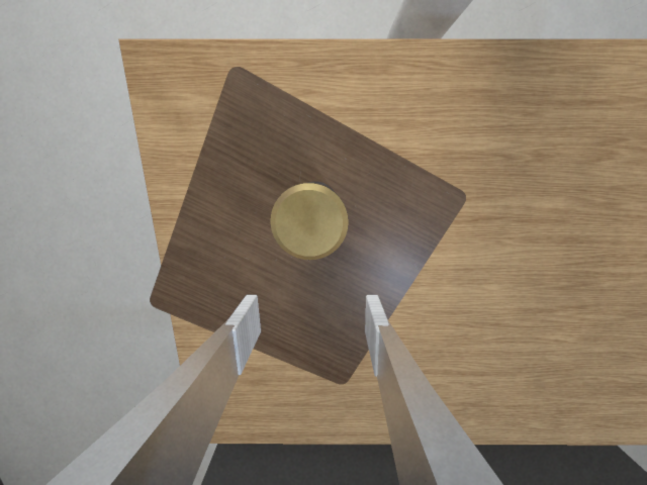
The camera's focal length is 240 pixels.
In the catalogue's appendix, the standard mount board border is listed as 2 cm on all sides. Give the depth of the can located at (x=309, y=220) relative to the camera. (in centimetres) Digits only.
15.7
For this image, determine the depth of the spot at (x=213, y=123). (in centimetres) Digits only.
26.4
